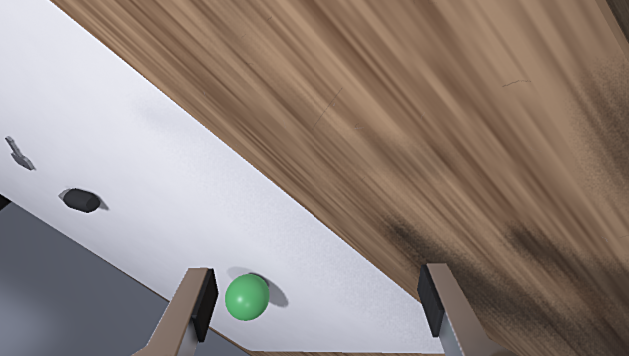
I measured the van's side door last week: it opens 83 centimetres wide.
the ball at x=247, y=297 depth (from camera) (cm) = 32
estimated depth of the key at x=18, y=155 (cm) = 36
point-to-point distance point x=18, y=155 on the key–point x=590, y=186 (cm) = 47
